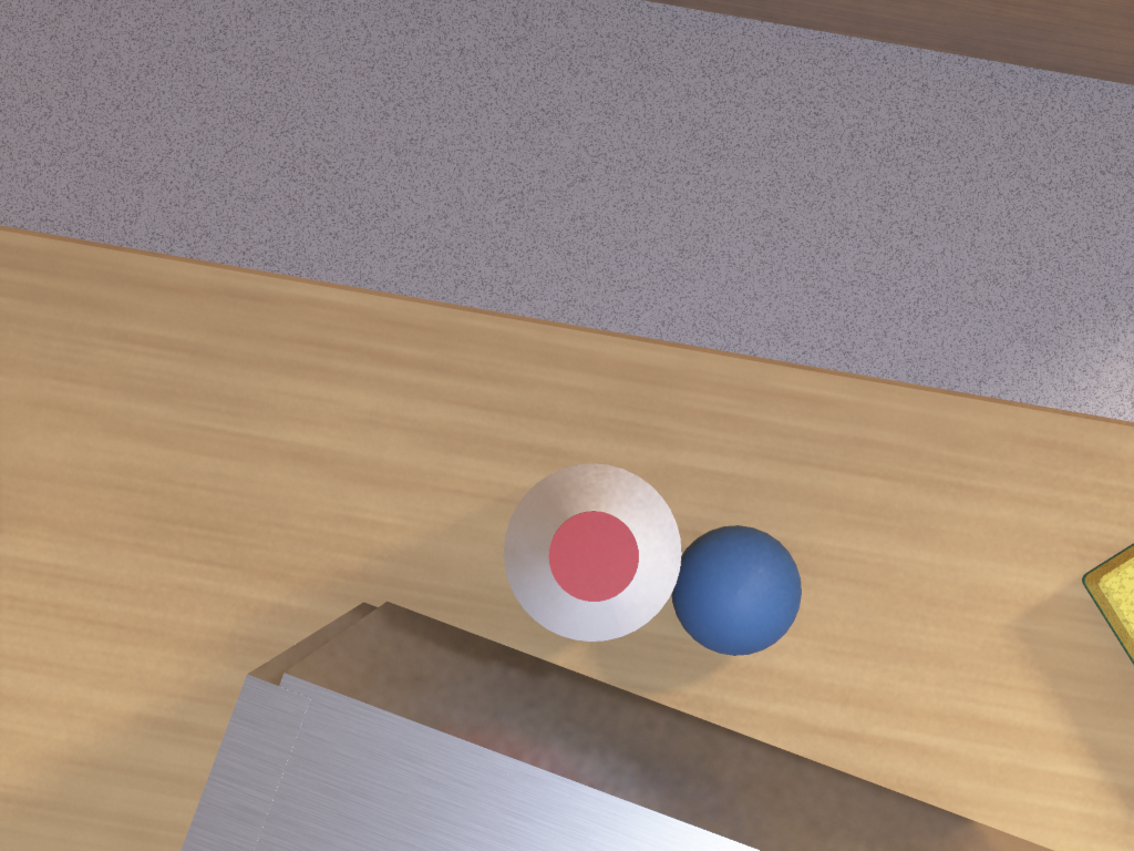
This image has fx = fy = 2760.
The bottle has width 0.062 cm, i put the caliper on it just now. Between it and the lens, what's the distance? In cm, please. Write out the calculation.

0.062 cm can't be right, so I'll go by the picture.
True span ≈ 6.2 cm
Opposite edges: (530, 490), (655, 615)
Span in pixels = √((655 - 530)² + (615 - 490)²) = 177 px
Distance from the camera = focal length × true span / span in pixels = 2760 × 6.2 / 177 = 96.7 cm
